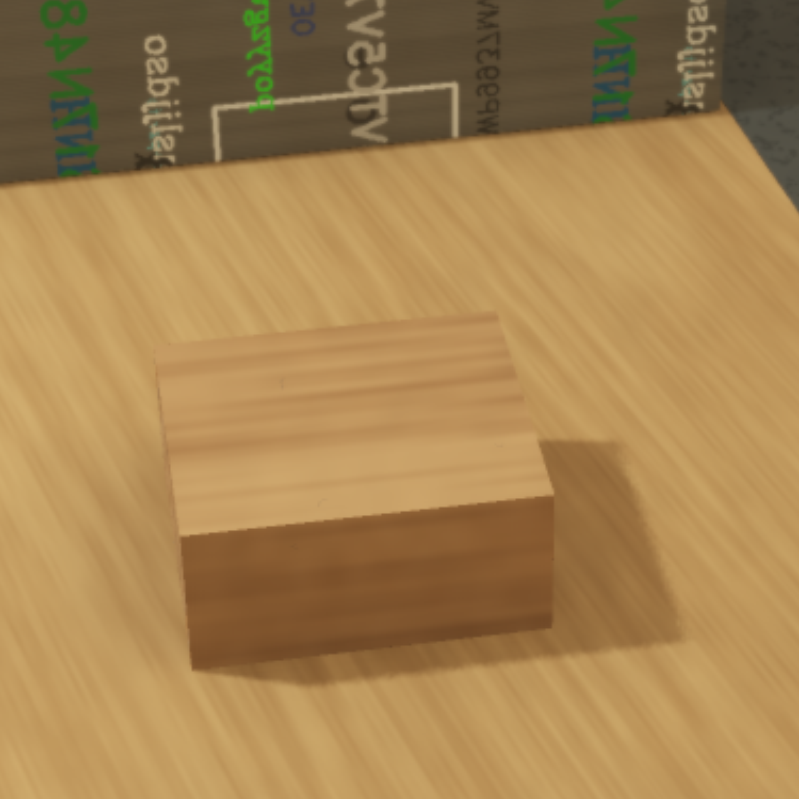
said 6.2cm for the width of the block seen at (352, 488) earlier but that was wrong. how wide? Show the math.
Distance from the camera ≈ 34.5 cm
Opposite edges: (171, 508), (543, 464)
Size in the image = √((543 − 171)² + (508 − 464)²) = 375 px
Focal length ≈ 2780 px
Physical size = distance from the camera × size in the image ÷ focal length = 34.5 × 375 ÷ 2780 = 4.7 cm
